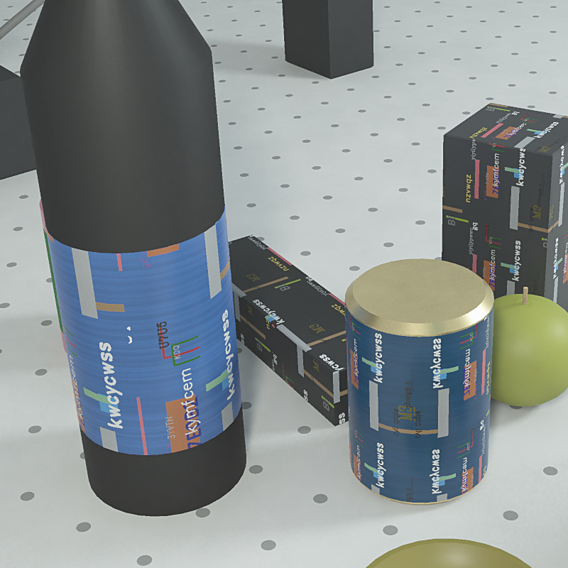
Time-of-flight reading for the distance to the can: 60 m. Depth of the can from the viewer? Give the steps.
60 m can't be right, so I'll go by the picture.
Actual span ≈ 12.7 cm
Edge pixels: (419, 258), (419, 505)
Span in pixels = 505 - 258 = 247 px
Focal length ≈ 1170 px
Depth = focal length * actual span / span in pixels = 1170 * 12.7 / 247 = 60.2 cm
